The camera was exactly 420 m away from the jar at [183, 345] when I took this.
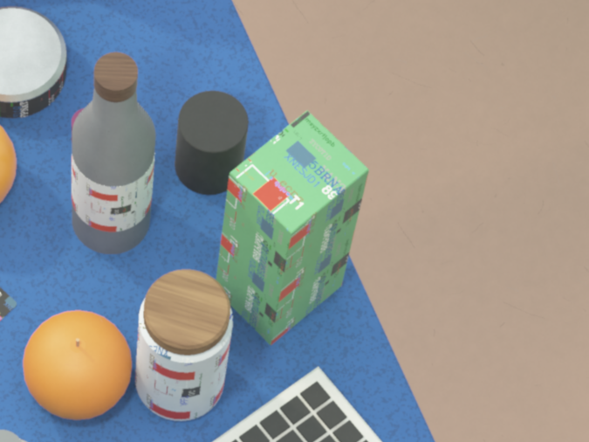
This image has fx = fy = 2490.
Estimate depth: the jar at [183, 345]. That 420 m doesn't fit this picture. I'd estimate 1.7 m.
